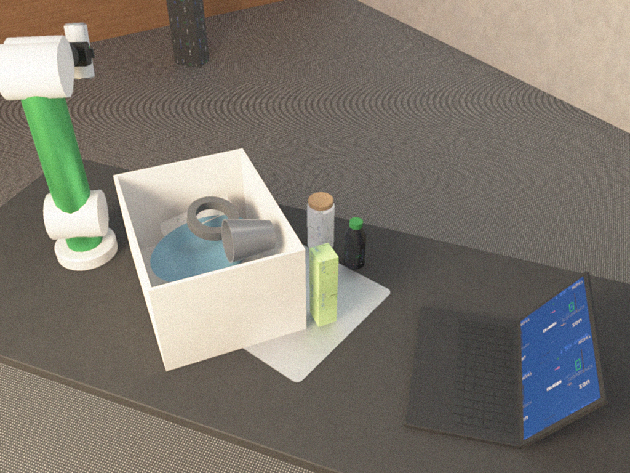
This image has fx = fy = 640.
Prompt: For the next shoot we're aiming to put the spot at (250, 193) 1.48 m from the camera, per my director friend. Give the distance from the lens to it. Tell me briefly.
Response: The camera is separated from the spot at (250, 193) by 1.51 m.

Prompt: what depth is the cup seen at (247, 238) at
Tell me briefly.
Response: Seen from the camera, the cup seen at (247, 238) lies at a depth of 1.26 m.

